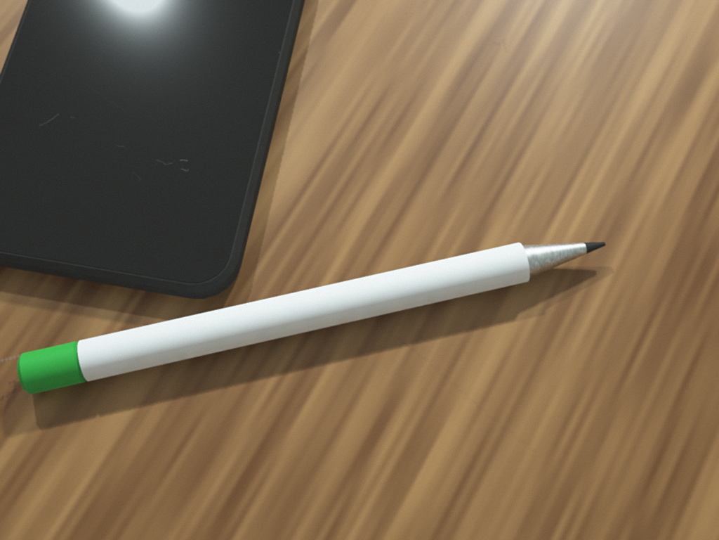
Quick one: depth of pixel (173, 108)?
23.7 centimetres
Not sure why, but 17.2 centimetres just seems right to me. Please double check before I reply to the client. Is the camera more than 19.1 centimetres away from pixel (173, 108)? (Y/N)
Y
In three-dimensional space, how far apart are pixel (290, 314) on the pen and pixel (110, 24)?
10 centimetres
